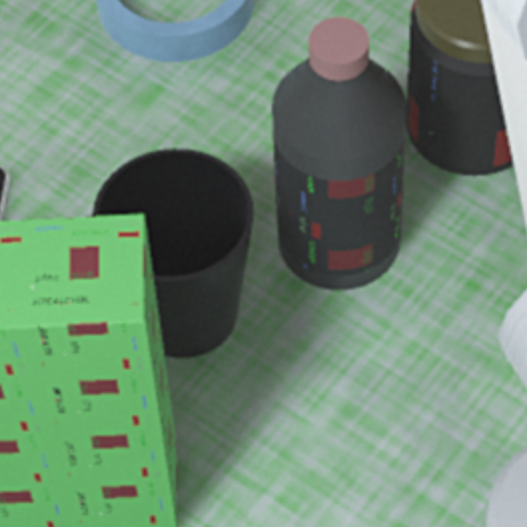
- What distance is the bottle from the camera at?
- ~41.9 inches.
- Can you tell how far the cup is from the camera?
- ~45.3 inches.
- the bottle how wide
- ~2.6 inches.
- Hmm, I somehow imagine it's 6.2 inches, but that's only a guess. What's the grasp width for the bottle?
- ~2.6 inches.
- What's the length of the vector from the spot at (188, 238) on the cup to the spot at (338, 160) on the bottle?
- ~4.9 inches.
